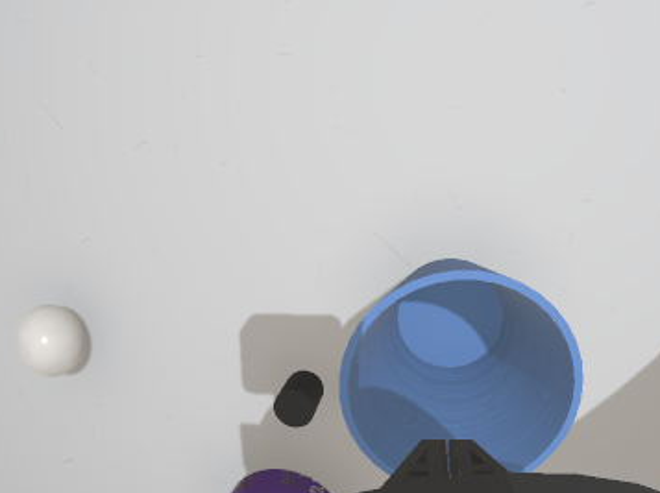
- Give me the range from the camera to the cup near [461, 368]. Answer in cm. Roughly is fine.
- 27 cm
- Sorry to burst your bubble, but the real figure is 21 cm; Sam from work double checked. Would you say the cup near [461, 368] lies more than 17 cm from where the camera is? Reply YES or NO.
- YES
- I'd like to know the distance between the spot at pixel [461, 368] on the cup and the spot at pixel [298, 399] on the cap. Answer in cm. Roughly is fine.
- 6 cm
